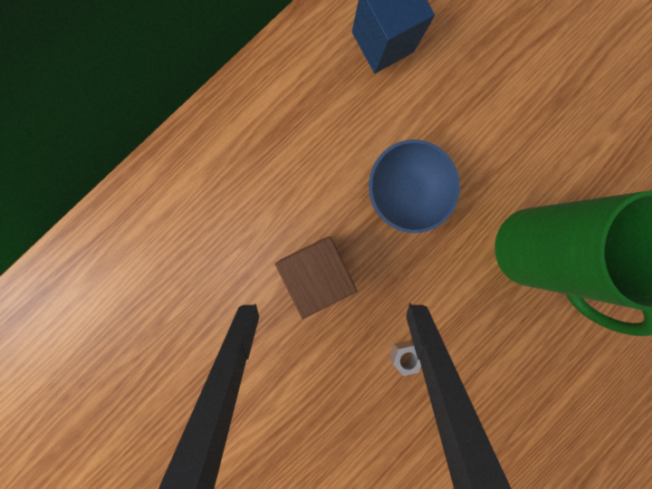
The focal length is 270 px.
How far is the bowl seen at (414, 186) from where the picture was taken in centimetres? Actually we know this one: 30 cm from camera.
30 cm.
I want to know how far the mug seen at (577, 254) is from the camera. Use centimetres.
22 cm.
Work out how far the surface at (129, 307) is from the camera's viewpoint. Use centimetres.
29 cm.
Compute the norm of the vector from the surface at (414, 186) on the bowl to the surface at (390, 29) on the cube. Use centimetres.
15 cm.
